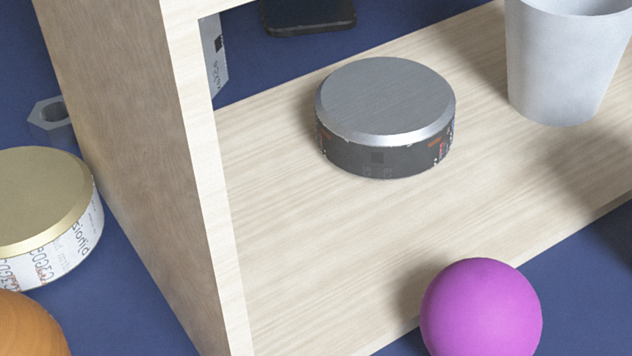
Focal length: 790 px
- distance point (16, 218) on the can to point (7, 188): 1 in
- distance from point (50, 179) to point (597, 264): 11.9 in
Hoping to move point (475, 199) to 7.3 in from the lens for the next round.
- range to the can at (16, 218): 16.5 in
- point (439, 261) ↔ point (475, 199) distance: 2 in
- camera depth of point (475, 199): 17.7 in
